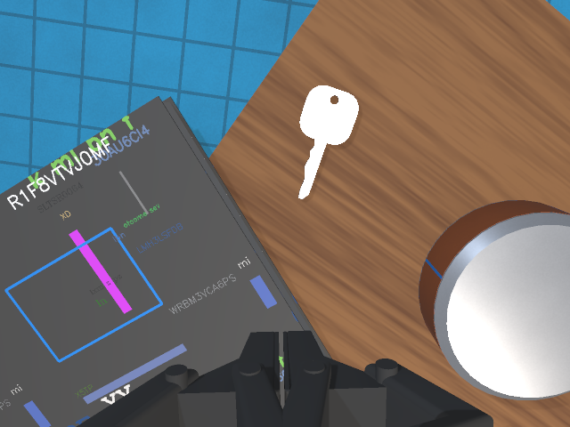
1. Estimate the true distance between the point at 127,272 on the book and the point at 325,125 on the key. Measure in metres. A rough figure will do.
0.11 meters.
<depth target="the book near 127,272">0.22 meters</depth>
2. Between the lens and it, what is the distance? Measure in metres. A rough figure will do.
0.22 meters.
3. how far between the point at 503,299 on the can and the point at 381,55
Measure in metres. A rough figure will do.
0.12 meters.
